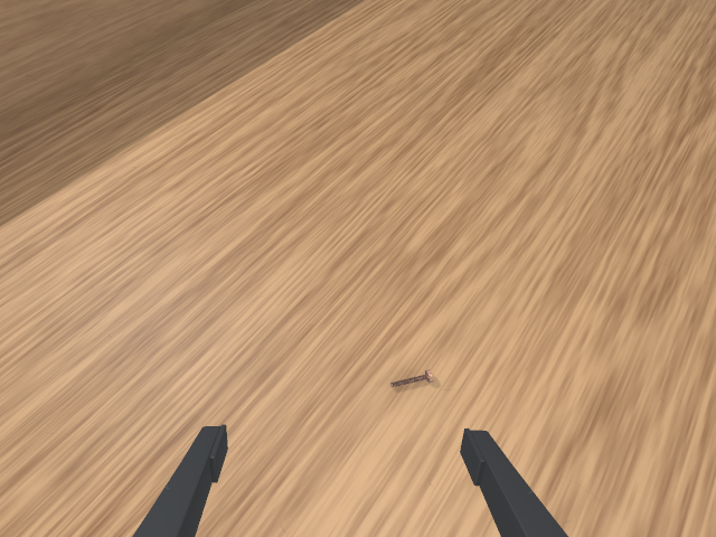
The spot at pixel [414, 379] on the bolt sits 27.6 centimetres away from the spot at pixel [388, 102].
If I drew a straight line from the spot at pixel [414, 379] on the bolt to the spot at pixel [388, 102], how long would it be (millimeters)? 276 millimeters
